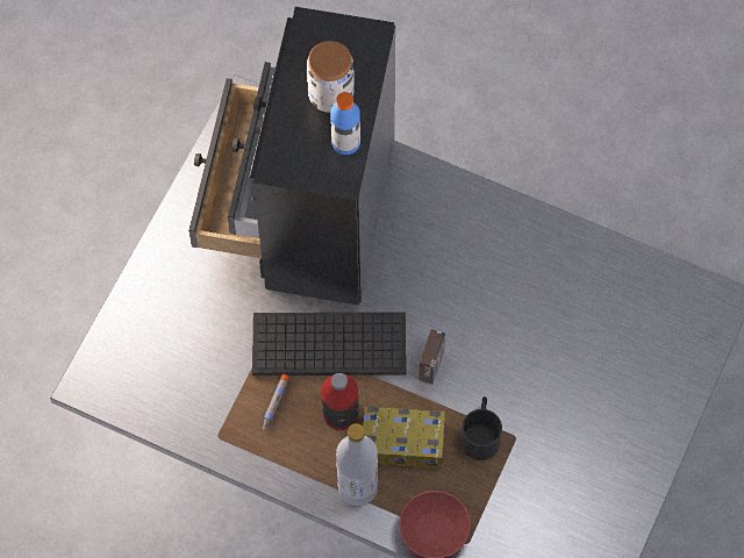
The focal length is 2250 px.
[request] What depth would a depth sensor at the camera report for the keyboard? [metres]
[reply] 4.4m.
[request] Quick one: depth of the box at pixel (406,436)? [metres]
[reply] 4.28m.
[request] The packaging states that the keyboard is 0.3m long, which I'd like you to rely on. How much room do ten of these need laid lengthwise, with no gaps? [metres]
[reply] 3m.
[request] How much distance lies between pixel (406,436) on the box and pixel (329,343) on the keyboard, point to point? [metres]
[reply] 0.26m.
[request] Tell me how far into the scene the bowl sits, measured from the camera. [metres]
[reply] 4.28m.
